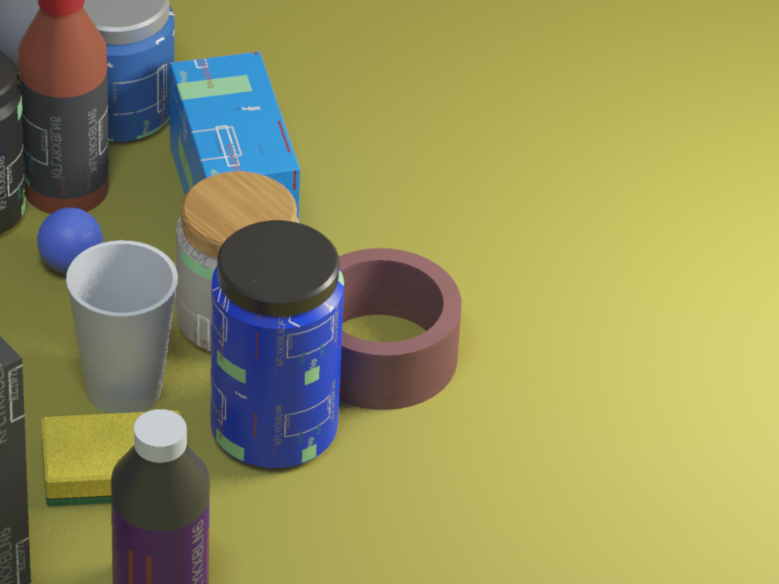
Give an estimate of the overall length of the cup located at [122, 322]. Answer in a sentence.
The overall length of the cup located at [122, 322] works out to 0.11 m.
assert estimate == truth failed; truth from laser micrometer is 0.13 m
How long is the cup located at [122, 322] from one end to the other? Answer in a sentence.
The longest visible dimension of the cup located at [122, 322] is 0.13 m.
